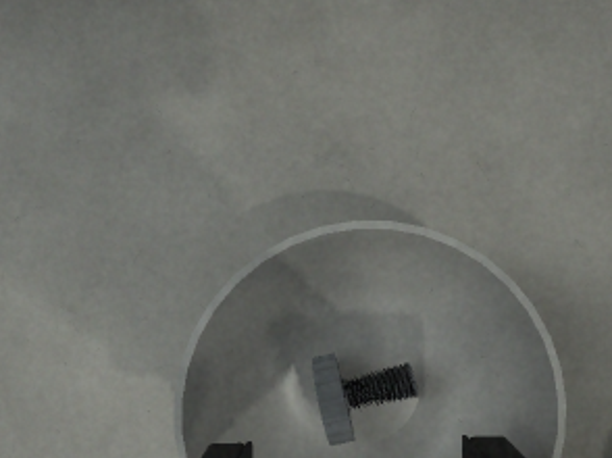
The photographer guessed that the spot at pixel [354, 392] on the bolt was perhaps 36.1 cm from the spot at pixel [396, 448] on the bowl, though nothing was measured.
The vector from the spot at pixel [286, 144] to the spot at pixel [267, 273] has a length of 7.2 cm.
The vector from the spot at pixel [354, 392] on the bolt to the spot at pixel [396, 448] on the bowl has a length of 4.9 cm.
